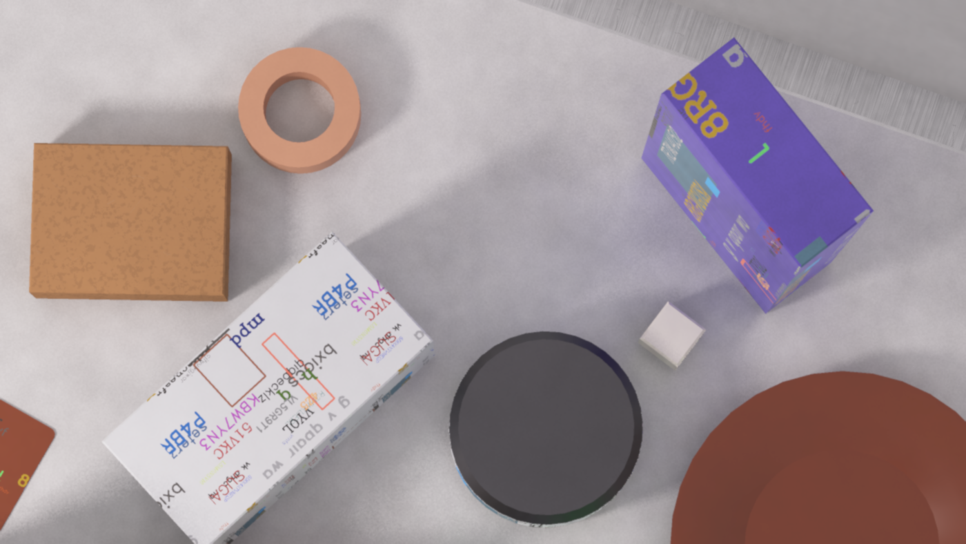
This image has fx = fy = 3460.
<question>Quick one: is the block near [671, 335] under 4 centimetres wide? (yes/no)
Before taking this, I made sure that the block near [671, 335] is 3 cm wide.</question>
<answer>Yes</answer>
